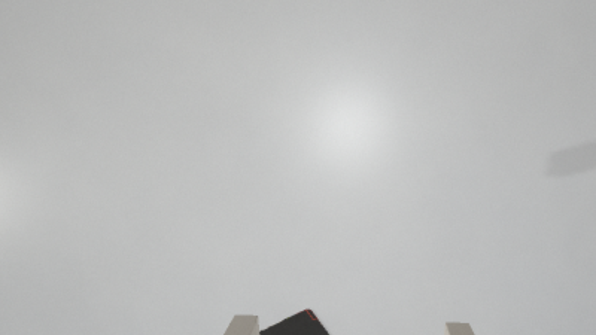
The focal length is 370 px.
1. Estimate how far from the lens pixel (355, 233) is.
198 mm
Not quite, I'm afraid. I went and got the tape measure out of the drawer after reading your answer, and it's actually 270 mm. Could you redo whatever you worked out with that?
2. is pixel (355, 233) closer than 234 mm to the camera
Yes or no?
no
